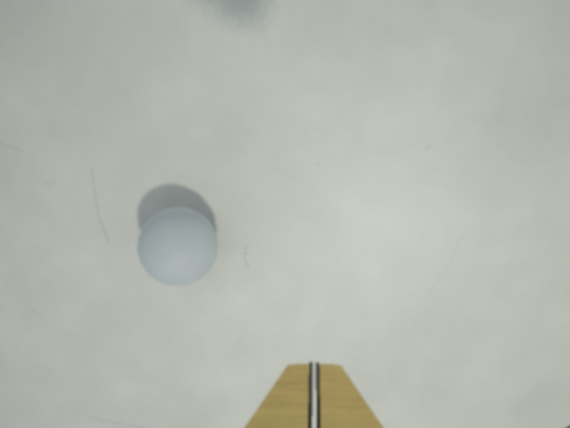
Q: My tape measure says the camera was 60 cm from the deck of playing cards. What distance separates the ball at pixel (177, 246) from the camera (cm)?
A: 25.2
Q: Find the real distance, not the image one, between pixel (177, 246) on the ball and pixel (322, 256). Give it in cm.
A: 8.6
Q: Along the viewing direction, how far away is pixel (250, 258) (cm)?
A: 29.5
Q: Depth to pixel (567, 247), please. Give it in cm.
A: 27.9
